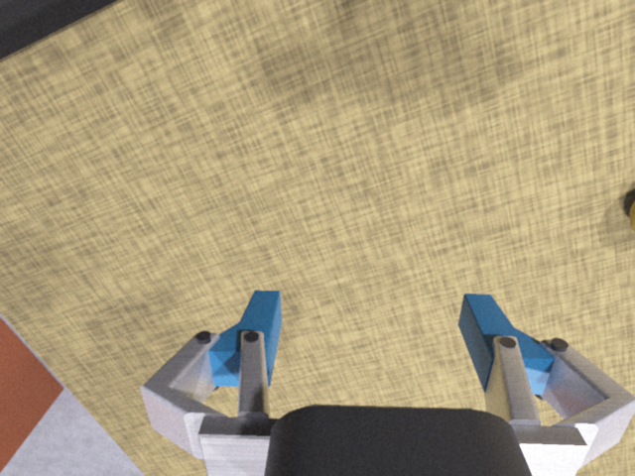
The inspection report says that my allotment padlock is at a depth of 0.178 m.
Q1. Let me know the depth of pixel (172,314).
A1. Approximately 0.352 m.

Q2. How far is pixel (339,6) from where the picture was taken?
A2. Approximately 0.24 m.

